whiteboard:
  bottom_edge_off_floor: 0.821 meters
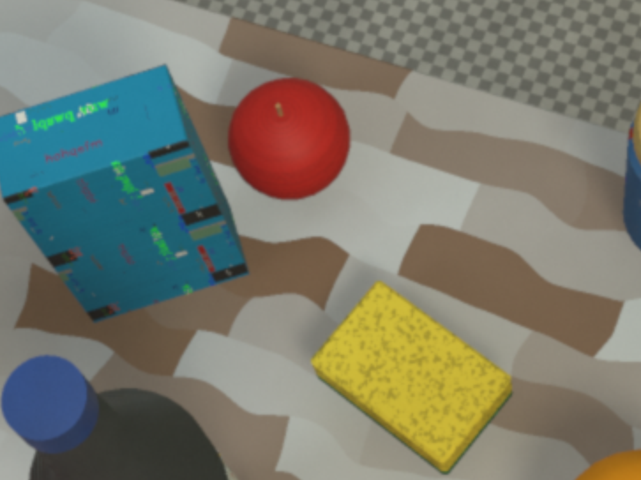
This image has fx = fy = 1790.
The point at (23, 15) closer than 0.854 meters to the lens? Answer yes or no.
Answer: no
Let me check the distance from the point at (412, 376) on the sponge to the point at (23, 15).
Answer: 0.321 meters
